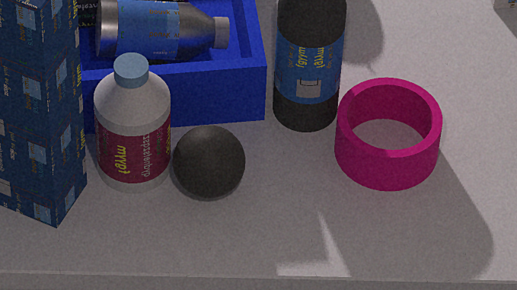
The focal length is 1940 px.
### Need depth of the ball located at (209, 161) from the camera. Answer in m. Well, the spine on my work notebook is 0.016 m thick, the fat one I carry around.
Close to 1.7 m.

